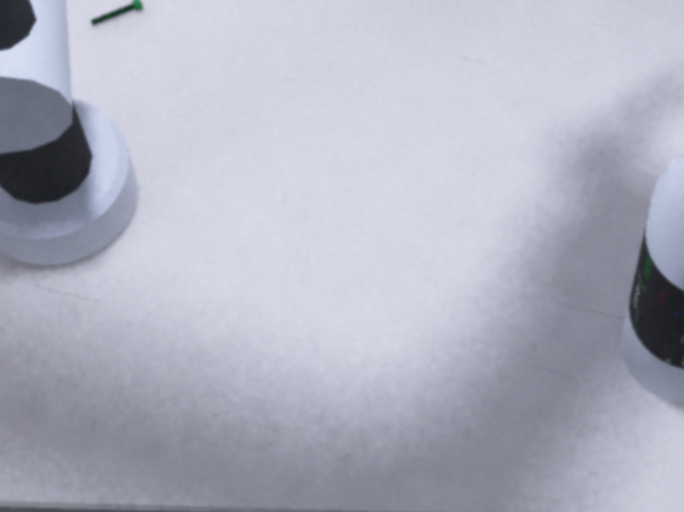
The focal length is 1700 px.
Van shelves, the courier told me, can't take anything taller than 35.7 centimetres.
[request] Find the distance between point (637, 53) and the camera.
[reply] approx. 88.5 centimetres
